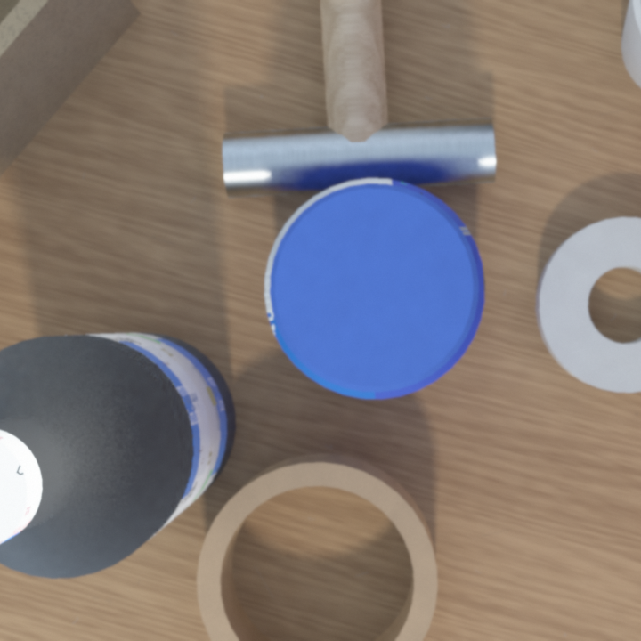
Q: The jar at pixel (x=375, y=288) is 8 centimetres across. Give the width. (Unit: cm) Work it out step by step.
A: Real span ≈ 8.0 cm (your figure)
There's nothing to calculate: the width is 8.0 cm.
